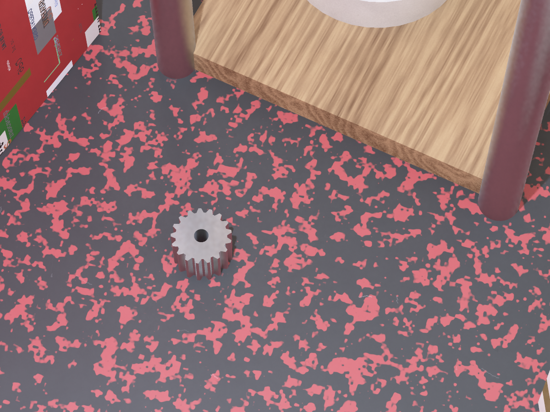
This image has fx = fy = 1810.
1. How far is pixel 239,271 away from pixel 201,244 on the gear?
0.027 metres
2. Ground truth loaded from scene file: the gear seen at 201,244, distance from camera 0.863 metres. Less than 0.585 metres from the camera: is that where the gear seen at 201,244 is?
no
